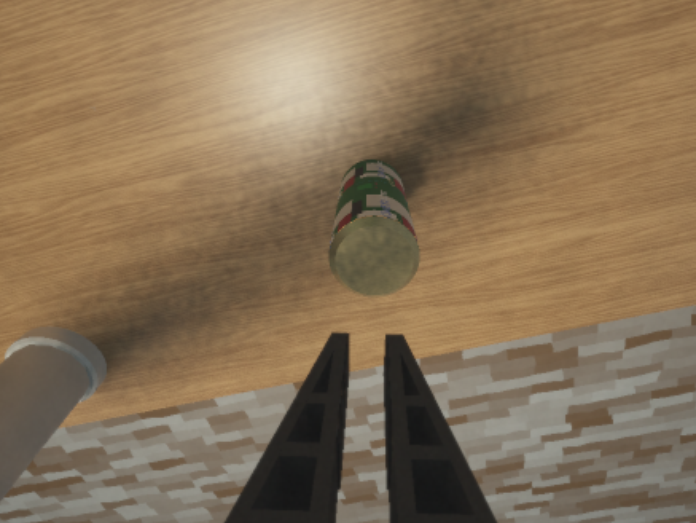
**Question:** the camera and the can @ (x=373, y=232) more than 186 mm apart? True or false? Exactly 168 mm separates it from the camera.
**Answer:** false

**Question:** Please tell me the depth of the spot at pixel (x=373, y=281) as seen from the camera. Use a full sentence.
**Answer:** The distance between the lens and the spot at pixel (x=373, y=281) is 179 mm.

